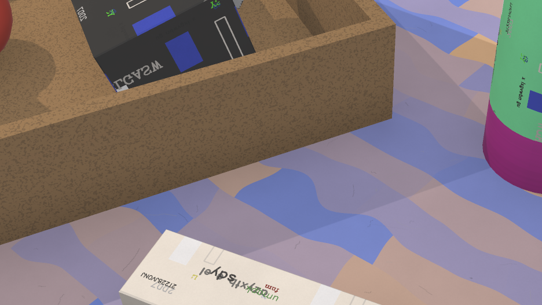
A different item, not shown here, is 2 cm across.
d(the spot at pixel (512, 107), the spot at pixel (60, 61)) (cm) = 33
